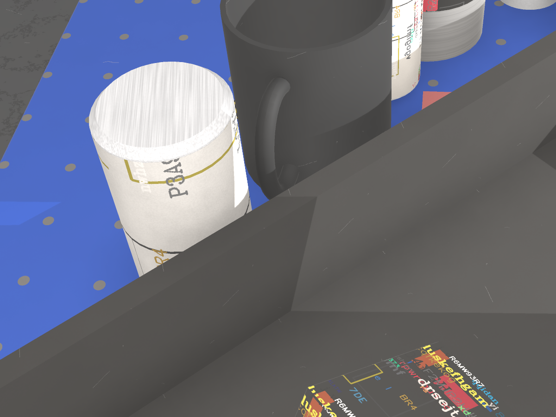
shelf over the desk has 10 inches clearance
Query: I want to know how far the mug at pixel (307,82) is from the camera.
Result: 17.2 inches
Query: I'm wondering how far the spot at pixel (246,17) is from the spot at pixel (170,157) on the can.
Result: 5.9 inches
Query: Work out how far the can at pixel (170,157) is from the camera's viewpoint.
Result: 14.6 inches
